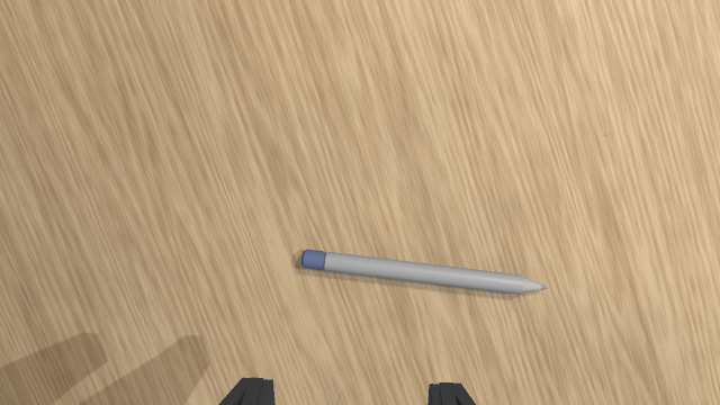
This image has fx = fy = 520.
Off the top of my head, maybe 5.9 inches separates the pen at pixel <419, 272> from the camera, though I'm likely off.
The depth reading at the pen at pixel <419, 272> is 8 inches.
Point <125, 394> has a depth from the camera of 9.2 inches.
